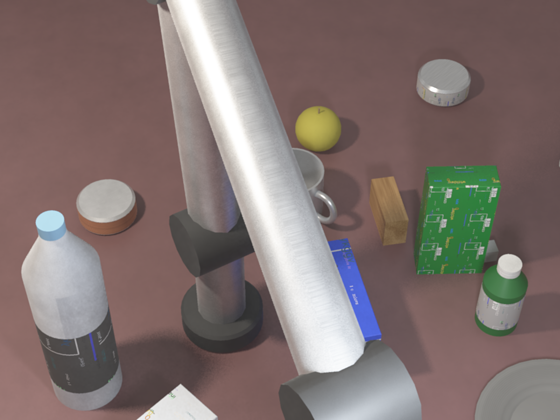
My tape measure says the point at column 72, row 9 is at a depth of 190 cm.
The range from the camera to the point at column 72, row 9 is 190 cm.
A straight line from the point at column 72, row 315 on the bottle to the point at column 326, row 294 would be 40.9 cm long.
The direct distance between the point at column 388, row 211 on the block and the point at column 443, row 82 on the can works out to 31.2 cm.
